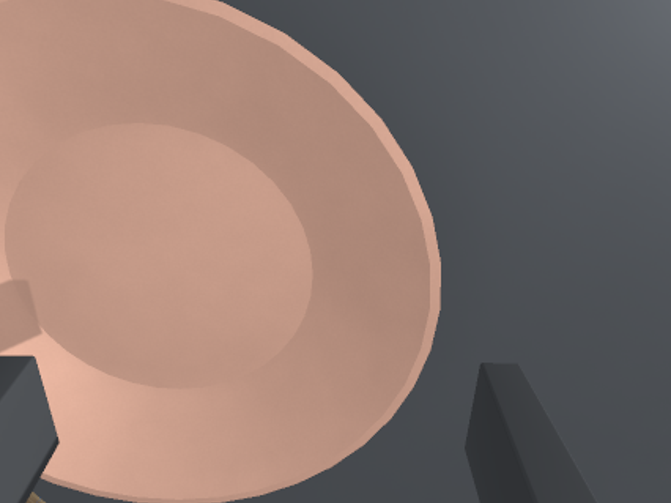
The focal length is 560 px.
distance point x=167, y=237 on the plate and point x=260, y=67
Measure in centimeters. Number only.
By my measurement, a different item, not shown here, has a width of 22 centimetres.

6.4

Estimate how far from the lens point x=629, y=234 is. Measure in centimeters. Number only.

17.8

